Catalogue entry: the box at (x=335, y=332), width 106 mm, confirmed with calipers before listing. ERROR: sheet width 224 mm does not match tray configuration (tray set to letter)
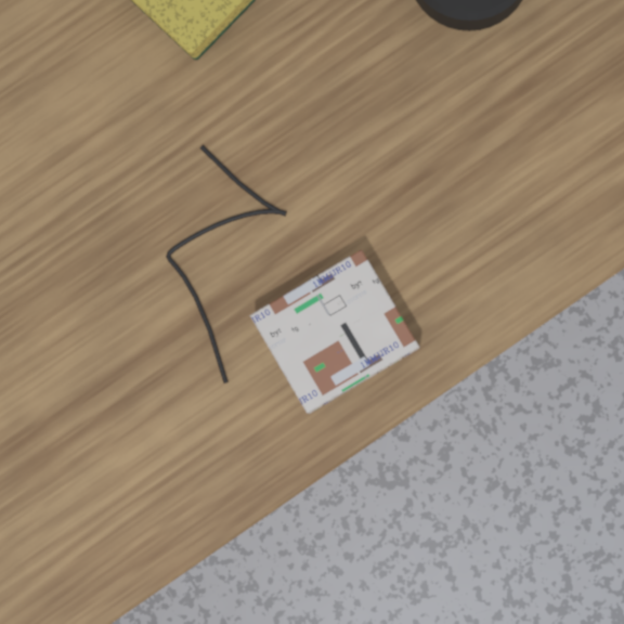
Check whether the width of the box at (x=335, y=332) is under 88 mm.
no
